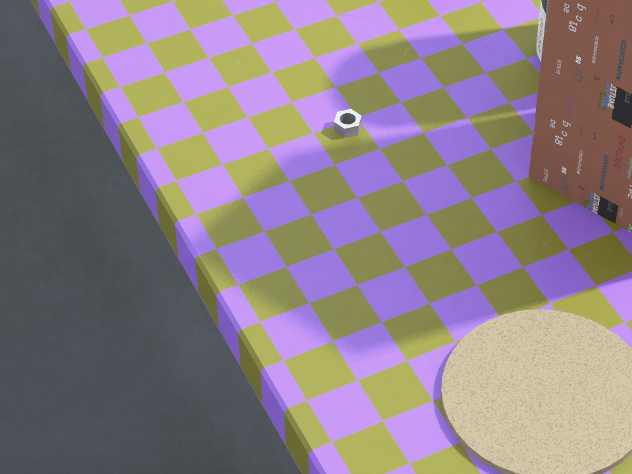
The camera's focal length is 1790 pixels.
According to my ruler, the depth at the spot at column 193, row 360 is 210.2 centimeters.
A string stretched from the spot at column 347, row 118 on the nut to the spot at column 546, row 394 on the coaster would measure 24.2 centimeters.
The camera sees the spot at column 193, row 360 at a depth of 210.2 centimeters.
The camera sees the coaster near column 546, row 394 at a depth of 97.5 centimeters.
